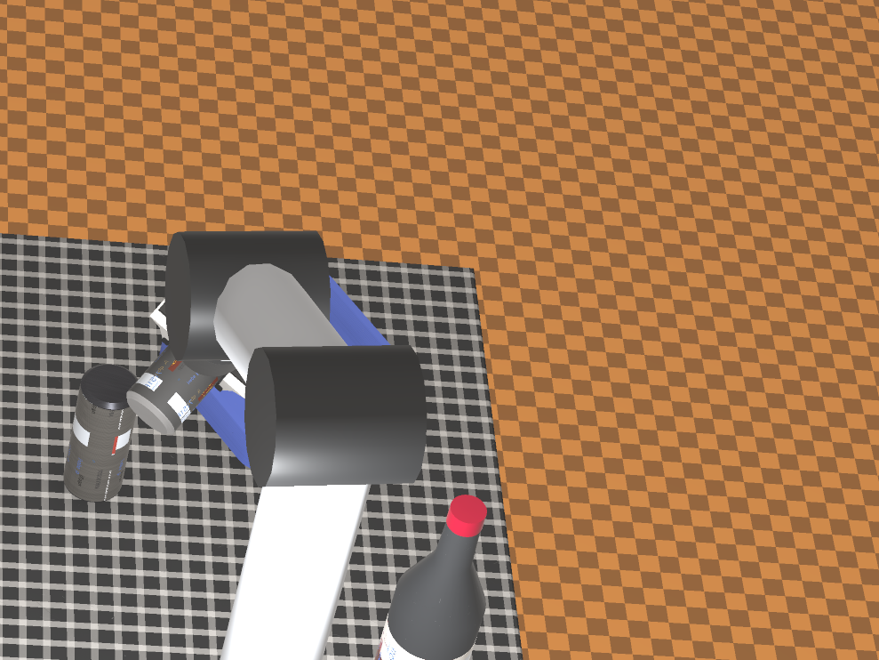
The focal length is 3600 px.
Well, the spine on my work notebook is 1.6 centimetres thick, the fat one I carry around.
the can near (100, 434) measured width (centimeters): 5
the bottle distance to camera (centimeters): 292
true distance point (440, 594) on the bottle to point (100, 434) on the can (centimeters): 38
